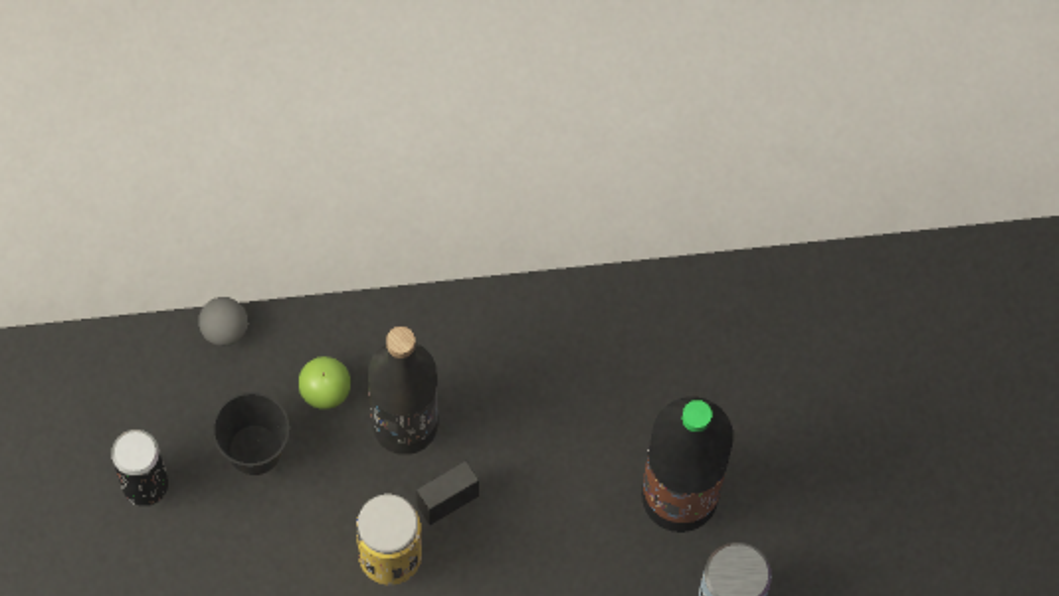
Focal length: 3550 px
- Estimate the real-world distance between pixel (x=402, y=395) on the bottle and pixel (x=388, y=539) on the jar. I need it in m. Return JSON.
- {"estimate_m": 0.16}
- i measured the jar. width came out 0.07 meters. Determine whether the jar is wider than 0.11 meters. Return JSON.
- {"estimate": false}
